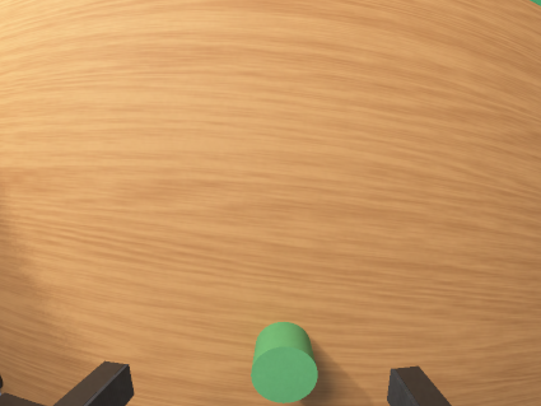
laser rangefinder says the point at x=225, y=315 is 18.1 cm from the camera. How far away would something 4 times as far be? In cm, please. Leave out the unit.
72.4
